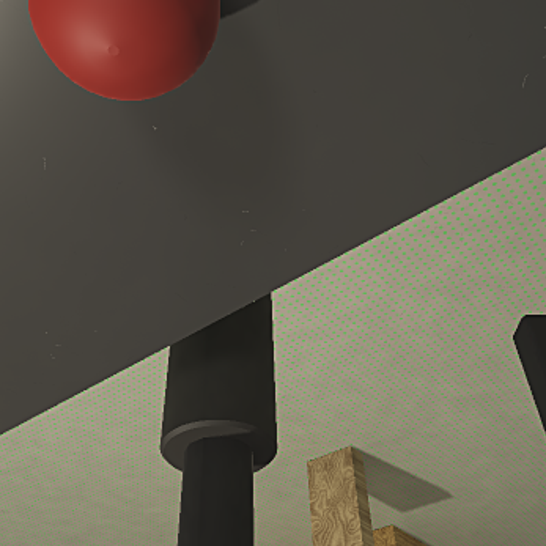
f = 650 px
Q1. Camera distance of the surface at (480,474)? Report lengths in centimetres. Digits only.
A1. 220.9

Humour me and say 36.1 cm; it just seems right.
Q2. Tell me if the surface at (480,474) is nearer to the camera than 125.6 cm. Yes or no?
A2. no

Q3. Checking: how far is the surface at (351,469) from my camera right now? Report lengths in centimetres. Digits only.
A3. 198.8

